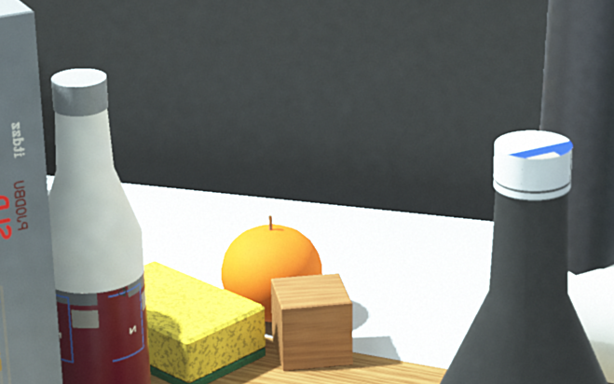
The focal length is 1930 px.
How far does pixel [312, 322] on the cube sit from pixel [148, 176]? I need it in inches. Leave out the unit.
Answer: 15.9
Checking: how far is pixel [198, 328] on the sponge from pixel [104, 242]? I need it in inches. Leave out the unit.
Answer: 6.2
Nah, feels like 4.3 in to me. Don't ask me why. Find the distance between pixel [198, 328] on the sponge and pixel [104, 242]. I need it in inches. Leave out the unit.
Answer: 6.2
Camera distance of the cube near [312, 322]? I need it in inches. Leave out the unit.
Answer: 47.7
